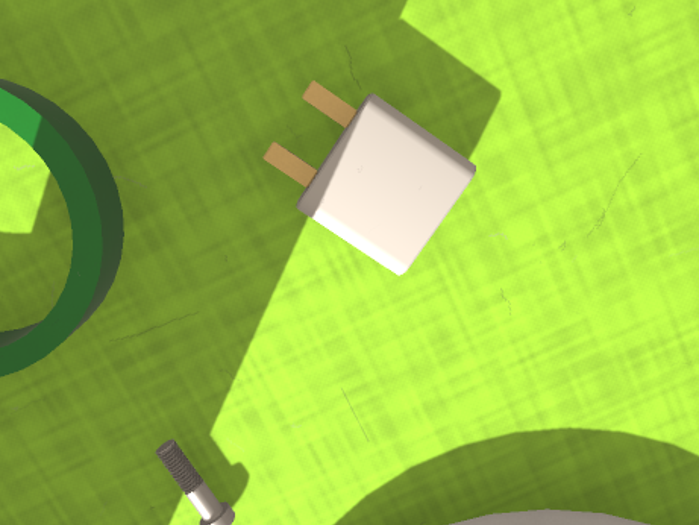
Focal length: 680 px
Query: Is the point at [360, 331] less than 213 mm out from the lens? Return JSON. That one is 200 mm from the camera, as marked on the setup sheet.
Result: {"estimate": true}
